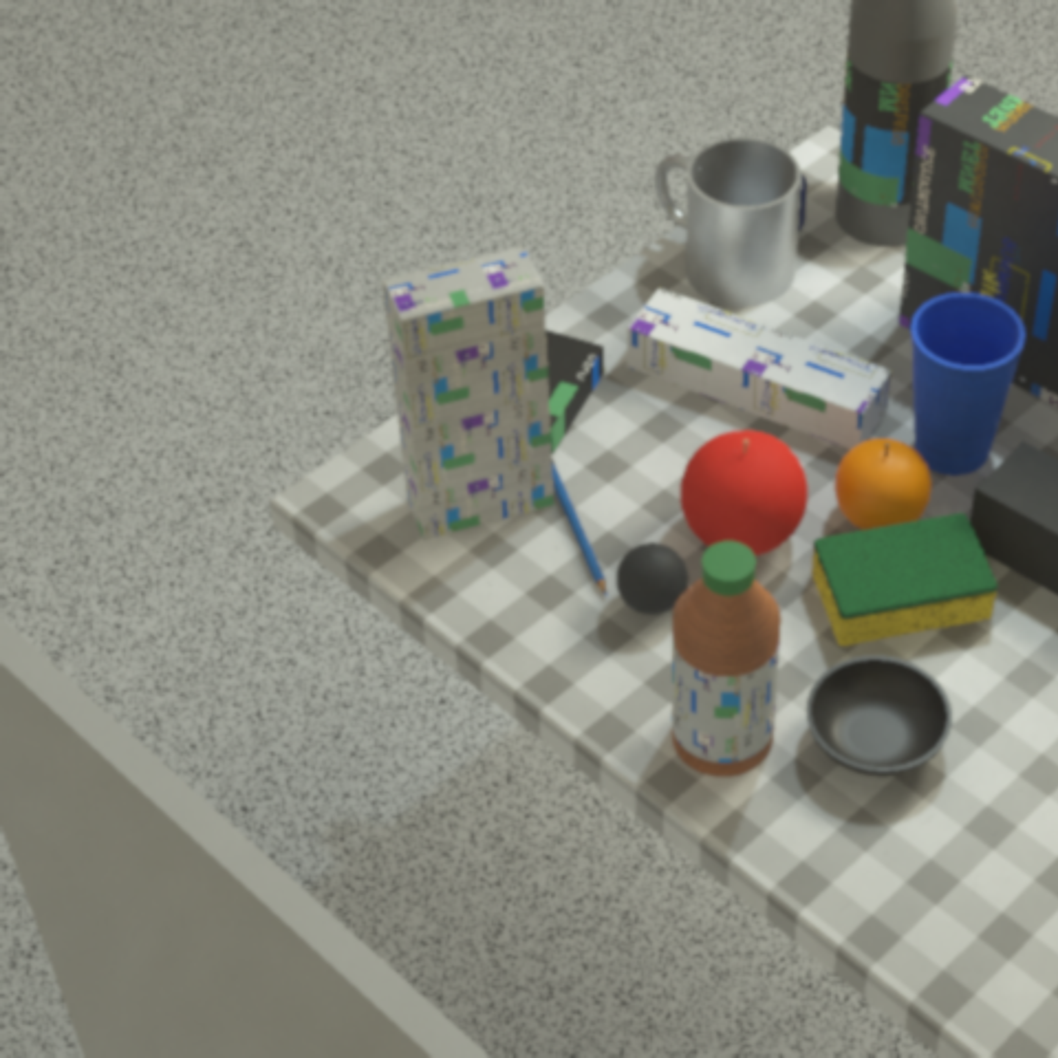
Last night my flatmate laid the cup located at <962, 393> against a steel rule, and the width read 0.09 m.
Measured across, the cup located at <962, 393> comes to 0.09 m.
